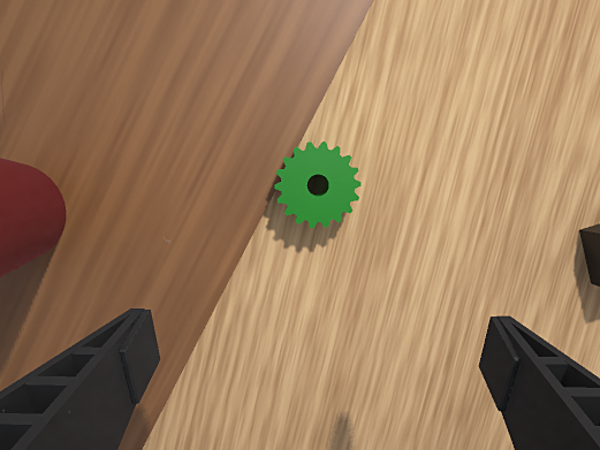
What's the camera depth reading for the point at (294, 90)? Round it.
20 cm
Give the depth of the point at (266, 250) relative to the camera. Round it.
21 cm
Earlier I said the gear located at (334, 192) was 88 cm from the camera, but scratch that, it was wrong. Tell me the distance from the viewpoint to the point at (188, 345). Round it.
21 cm
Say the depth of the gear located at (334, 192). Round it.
19 cm
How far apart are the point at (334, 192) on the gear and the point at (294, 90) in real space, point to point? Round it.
6 cm
